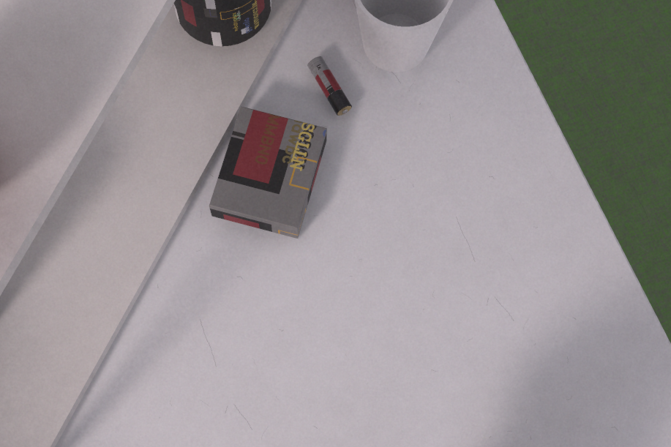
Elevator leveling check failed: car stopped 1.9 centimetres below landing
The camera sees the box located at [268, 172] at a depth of 91 centimetres.
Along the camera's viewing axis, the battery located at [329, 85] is 94.7 centimetres out.
